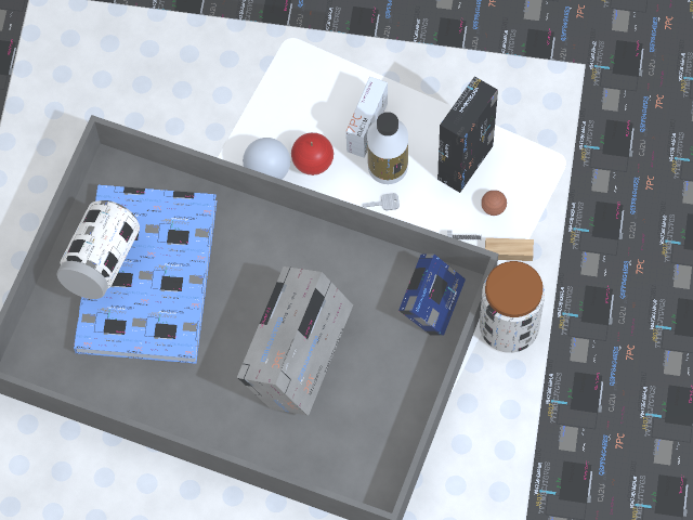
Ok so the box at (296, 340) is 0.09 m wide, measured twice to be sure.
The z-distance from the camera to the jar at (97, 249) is 2.61 m.
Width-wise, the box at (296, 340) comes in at 0.09 m.
